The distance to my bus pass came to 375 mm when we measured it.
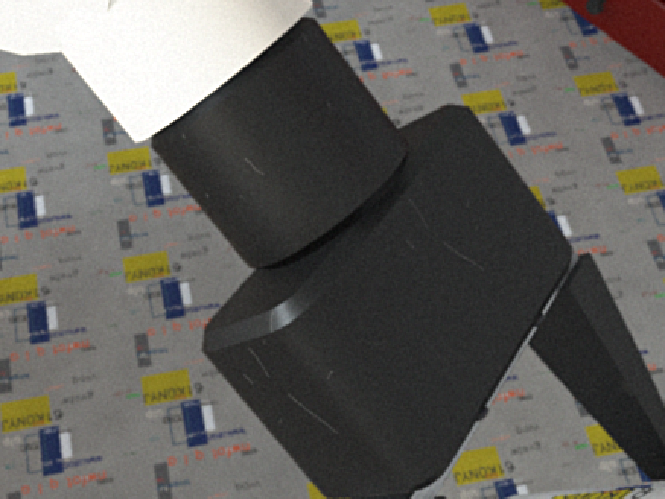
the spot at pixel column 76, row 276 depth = 1479 mm
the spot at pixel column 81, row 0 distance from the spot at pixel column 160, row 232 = 1308 mm
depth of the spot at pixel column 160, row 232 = 1520 mm
